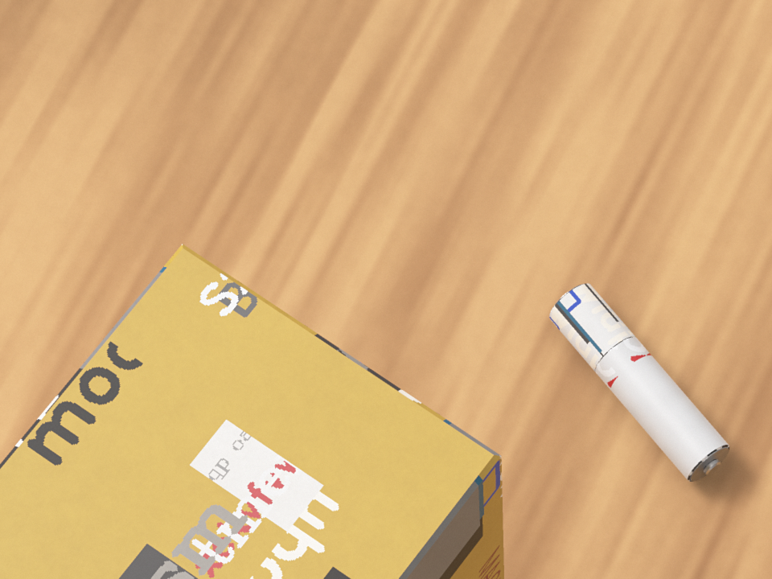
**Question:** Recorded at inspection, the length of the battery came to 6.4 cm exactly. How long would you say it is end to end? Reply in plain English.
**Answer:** The overall length of the battery works out to 6.4 cm.

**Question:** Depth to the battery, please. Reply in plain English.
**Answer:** The battery has a depth from the camera of 103 cm.

